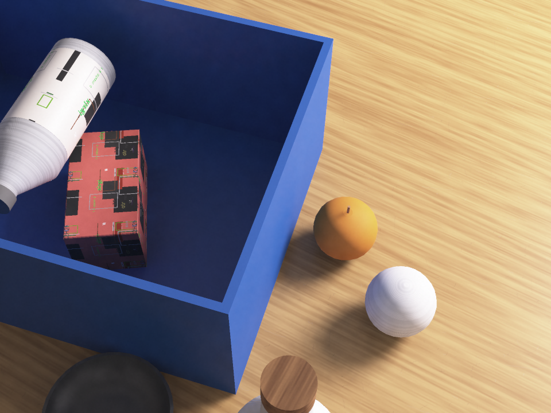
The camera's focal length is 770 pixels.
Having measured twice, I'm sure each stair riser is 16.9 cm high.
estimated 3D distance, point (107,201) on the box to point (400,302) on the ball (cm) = 29.4
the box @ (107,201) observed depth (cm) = 73.9
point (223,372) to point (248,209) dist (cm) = 20.5
